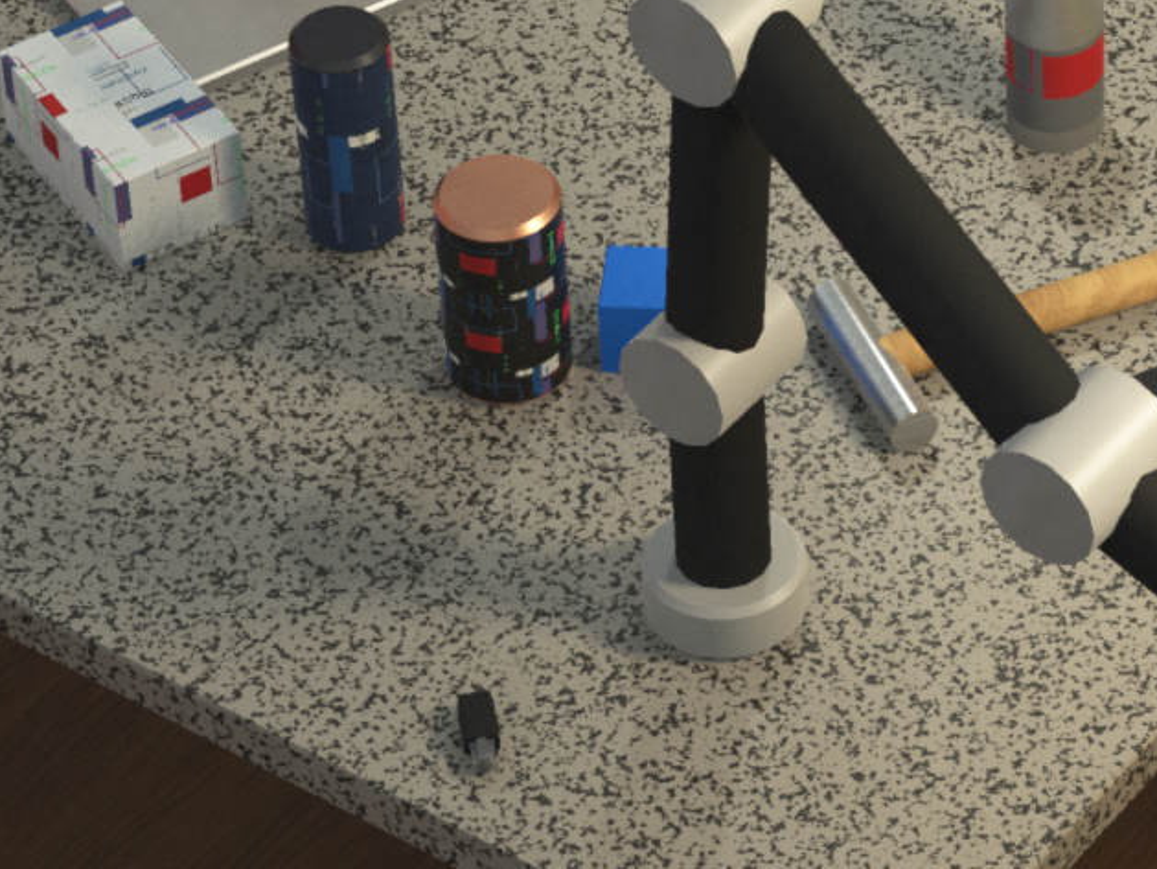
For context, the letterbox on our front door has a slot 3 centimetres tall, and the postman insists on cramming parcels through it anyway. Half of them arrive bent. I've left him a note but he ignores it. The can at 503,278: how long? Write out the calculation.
Depth ≈ 386.6 cm
Endpoints: (494, 154), (511, 404)
Size in the image = √((511 − 494)² + (404 − 154)²) = 251 px
Focal length ≈ 7540 px
Physical size = depth × size in the image / focal length = 386.6 × 251 / 7540 = 12.9 cm
